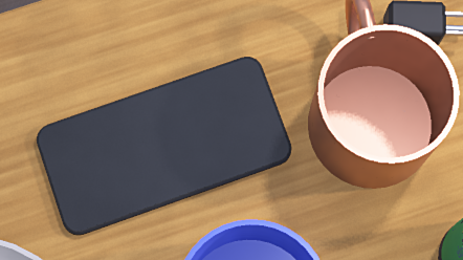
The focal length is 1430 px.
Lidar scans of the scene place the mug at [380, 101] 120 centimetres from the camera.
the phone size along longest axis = 19.7 centimetres.
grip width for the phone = 9.6 centimetres.
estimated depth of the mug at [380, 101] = 120 centimetres.
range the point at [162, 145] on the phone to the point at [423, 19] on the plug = 23.9 centimetres.
